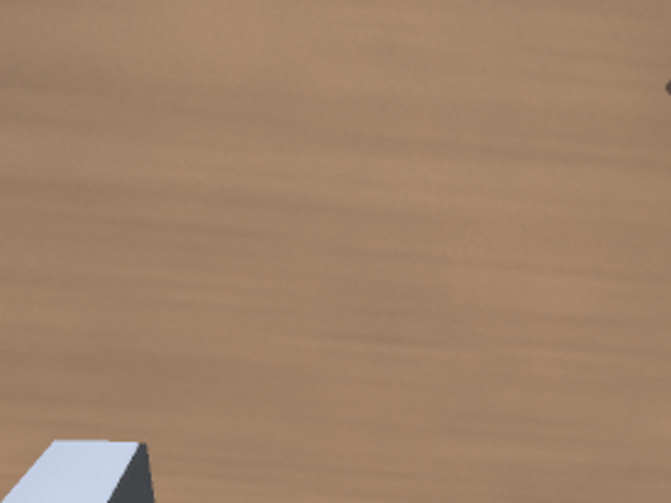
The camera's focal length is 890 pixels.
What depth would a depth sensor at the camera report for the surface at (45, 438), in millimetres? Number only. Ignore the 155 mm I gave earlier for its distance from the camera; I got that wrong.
173

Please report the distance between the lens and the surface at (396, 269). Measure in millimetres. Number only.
150

